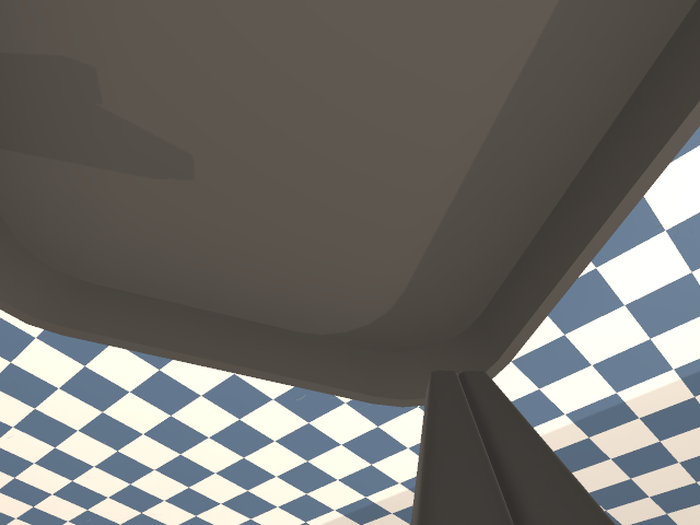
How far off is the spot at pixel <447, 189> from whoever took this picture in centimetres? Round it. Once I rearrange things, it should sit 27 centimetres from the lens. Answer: 15 centimetres
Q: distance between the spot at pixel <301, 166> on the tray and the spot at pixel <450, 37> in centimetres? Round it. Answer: 5 centimetres
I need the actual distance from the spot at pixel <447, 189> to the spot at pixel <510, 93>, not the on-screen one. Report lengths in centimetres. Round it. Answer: 3 centimetres
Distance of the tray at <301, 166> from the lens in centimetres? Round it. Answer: 14 centimetres
